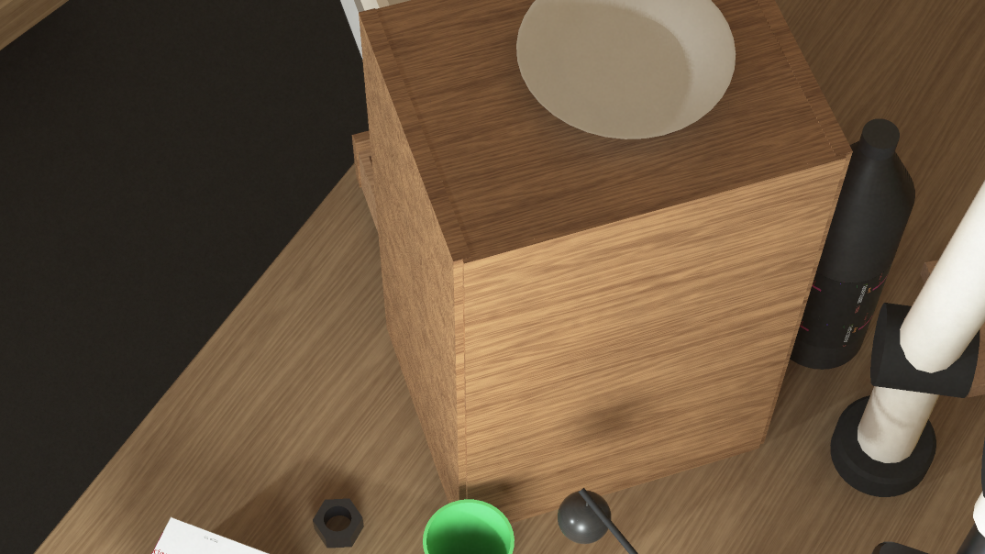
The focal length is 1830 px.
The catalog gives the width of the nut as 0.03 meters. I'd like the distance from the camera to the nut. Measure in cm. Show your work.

True size = 3.0 cm, as given
Edge pixels: (314, 524), (362, 522)
Apparent size = √((362 - 314)² + (524 - 522)²) = 48 px
Depth = focal length × true size / apparent size = 1830 × 3.0 / 48 = 114.4 cm
